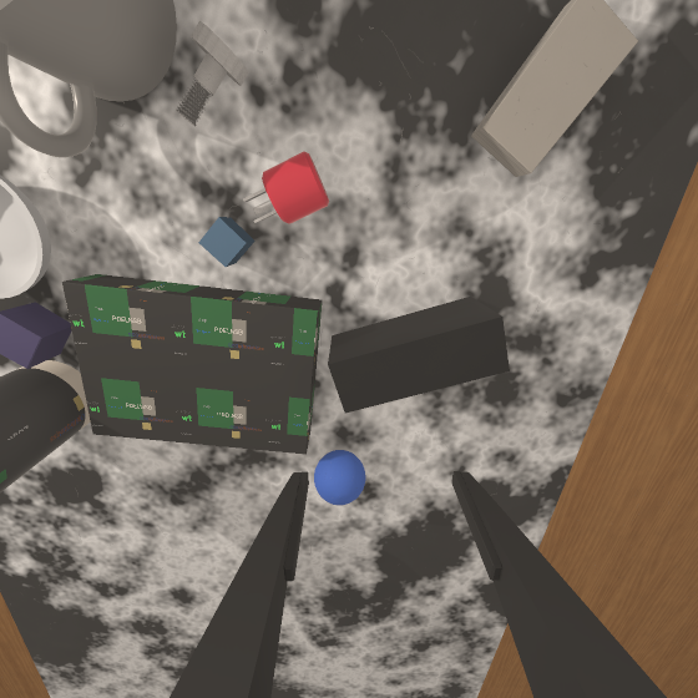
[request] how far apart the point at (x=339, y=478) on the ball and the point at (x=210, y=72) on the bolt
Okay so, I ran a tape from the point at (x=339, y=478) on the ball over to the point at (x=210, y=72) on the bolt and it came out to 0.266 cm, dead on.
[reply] I think there's been a mix-up: it looks like 0.266 metres, not 0.266 cm.
